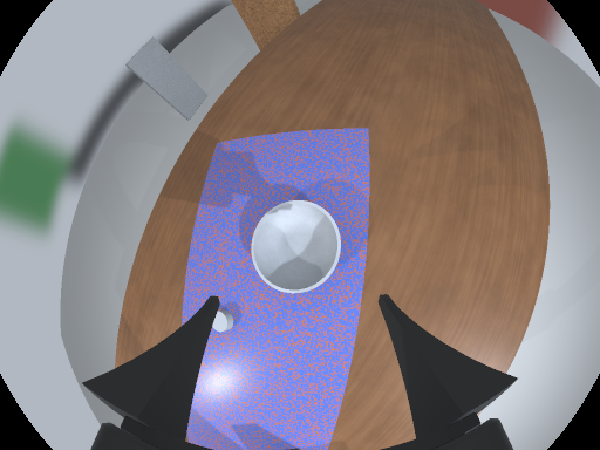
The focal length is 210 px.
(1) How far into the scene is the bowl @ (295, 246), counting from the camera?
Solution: Approx. 21.2 cm.
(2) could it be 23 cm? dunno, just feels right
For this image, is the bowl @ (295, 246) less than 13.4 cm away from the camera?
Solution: Nope.
